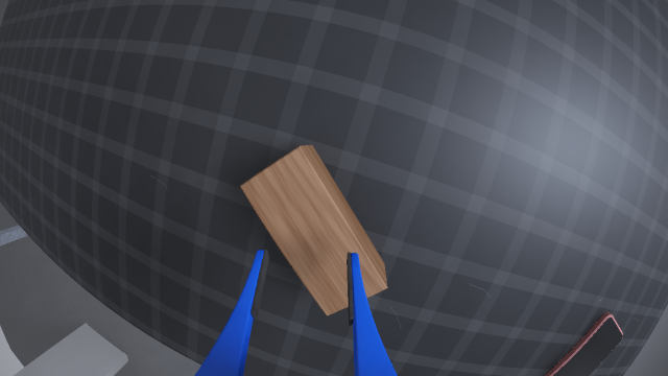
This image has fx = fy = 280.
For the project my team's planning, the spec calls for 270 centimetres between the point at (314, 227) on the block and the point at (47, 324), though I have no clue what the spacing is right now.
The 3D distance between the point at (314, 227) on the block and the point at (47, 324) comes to 283.8 centimetres.
